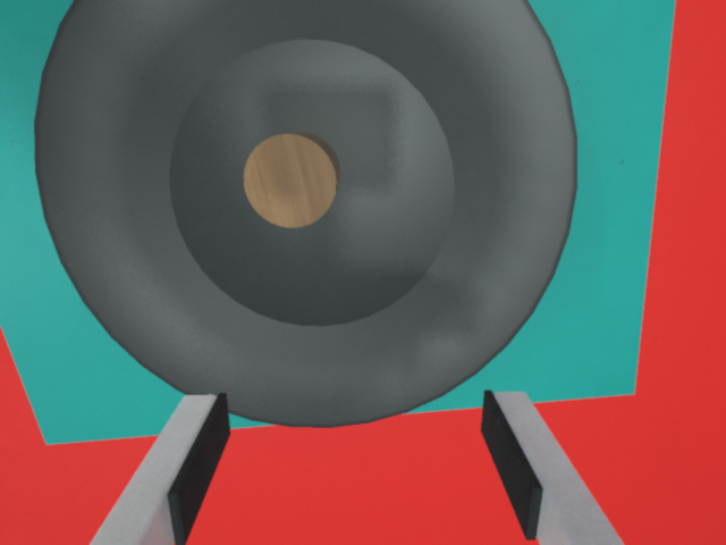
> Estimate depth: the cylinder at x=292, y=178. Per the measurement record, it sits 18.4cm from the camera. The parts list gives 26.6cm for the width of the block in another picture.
Depth: 18.4cm.
